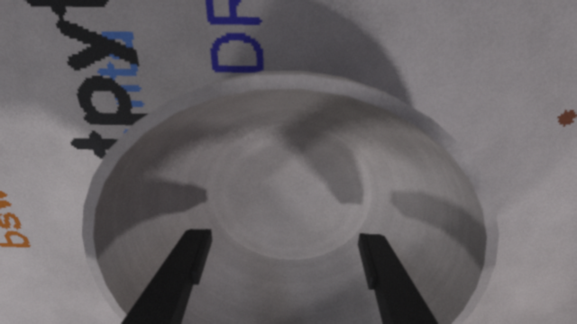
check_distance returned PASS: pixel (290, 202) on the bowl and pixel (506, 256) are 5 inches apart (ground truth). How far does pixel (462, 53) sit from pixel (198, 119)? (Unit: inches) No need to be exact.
4 inches
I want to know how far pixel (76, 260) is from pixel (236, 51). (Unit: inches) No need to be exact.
6 inches
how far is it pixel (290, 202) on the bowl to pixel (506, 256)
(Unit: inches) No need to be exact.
5 inches
